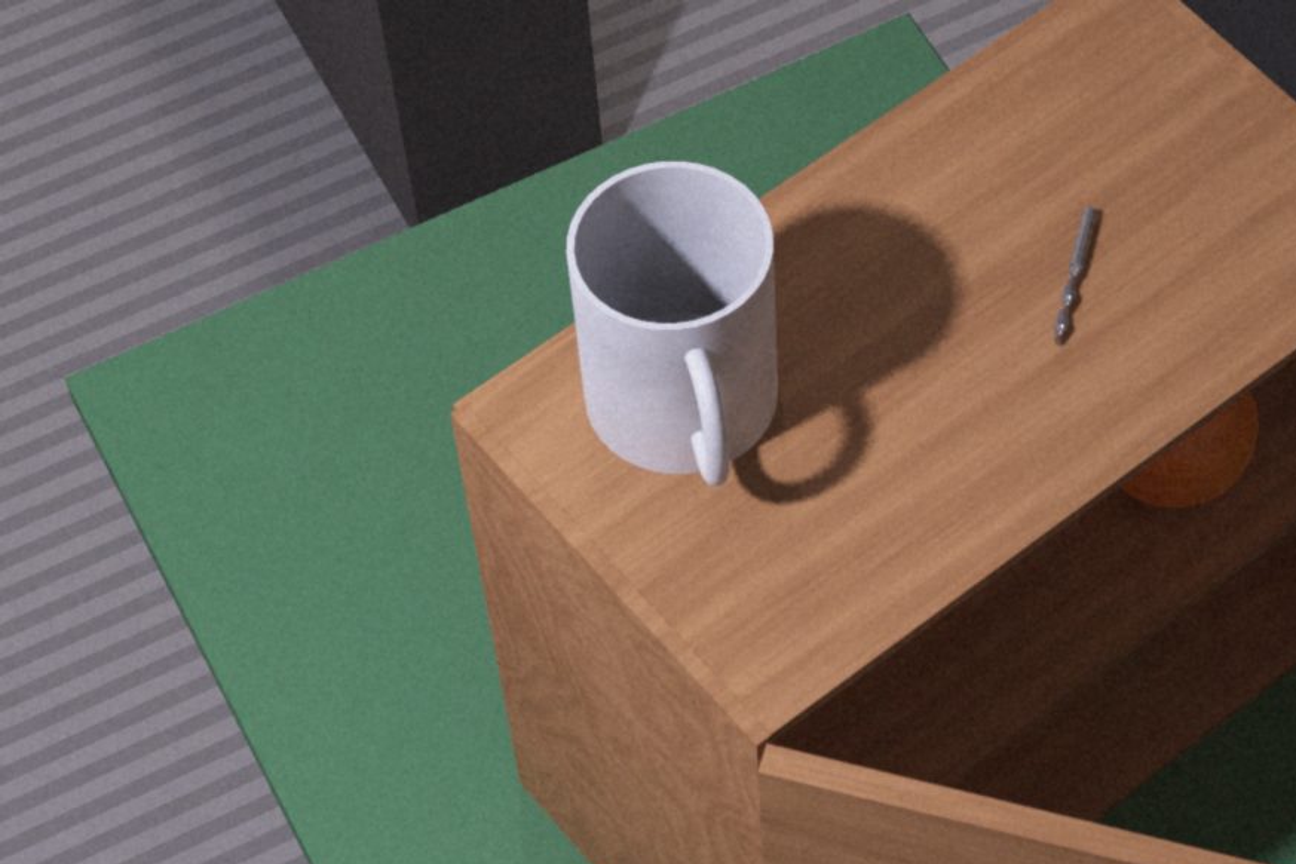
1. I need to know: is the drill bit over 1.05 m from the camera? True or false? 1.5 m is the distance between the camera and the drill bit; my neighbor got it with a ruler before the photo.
true
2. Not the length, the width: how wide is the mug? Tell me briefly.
0.08 m
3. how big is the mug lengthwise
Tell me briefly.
0.13 m end to end.
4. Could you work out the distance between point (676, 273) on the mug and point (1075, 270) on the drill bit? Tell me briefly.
I get 0.18 m.
